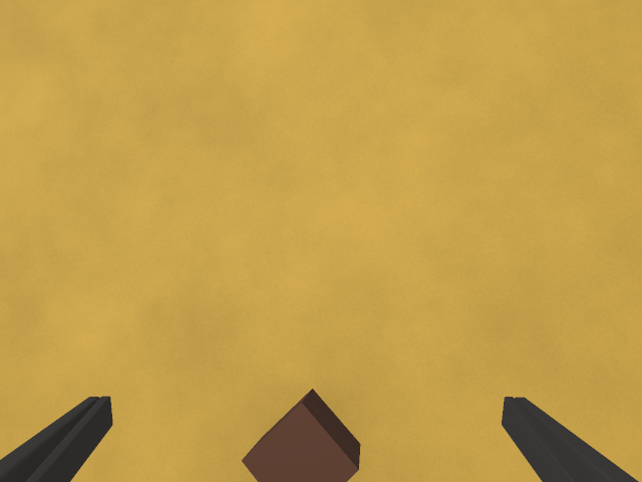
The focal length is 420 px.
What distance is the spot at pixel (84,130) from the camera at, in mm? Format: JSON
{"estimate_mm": 191}
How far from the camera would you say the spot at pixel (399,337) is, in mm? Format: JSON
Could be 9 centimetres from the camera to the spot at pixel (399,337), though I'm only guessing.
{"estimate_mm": 160}
